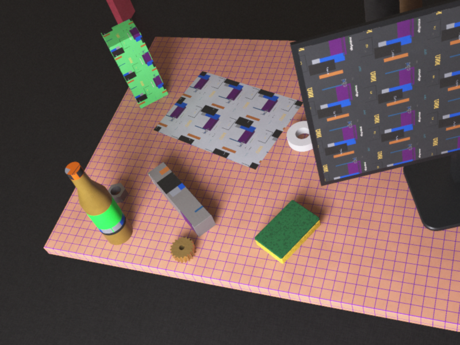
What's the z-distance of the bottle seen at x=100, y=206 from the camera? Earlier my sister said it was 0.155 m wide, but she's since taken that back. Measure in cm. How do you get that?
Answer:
Actual size ≈ 5.9 cm
Edge pixels: (85, 212), (109, 193)
Size in pixels = √((109 − 85)² + (212 − 193)²) = 31 px
Focal length ≈ 620 px
Depth = focal length × actual size / size in pixels = 620 × 5.9 / 31 = 118.0 cm
